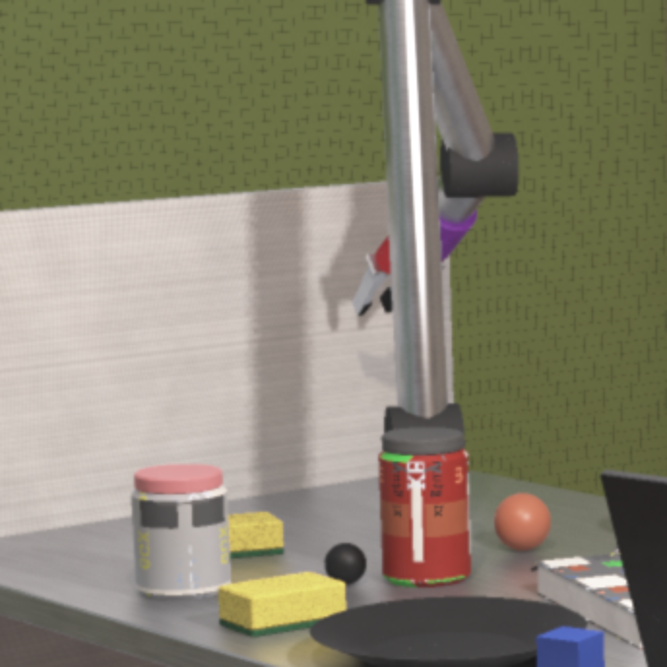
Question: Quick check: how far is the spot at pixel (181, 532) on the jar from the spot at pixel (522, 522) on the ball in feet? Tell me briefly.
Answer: Approximately 1.2 feet.

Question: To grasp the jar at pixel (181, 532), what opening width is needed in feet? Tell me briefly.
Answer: I'd put it at 0.3 feet.

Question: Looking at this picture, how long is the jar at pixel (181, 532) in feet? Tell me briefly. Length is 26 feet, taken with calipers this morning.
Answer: About 0.4 feet, going by the photo. Is 26 feet a typo?

